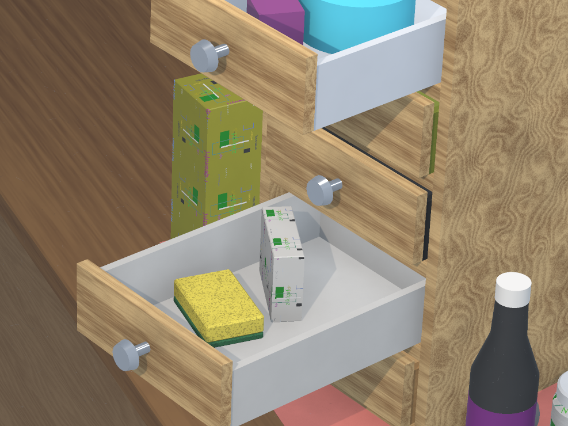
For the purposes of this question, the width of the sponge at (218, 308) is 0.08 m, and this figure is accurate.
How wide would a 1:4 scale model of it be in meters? 0.02 m
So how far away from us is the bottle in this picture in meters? approximately 2.89 m
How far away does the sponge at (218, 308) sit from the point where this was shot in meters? approximately 3.02 m
